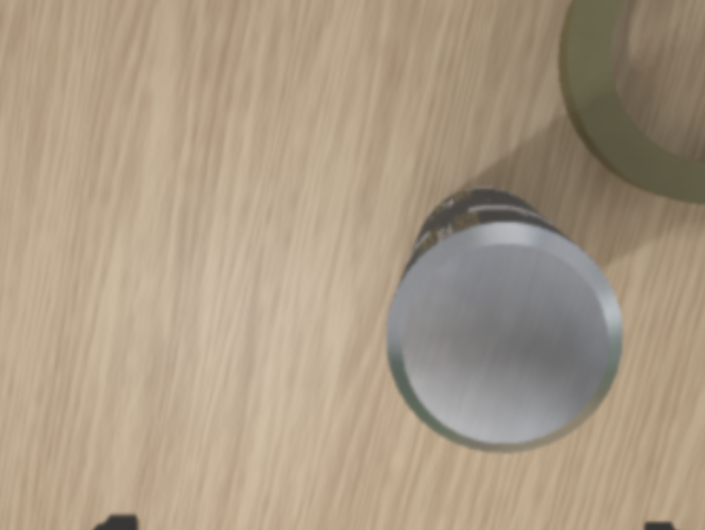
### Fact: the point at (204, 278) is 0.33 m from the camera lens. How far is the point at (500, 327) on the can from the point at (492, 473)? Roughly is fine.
Approximately 0.18 m.

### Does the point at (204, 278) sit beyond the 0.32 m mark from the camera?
Yes.

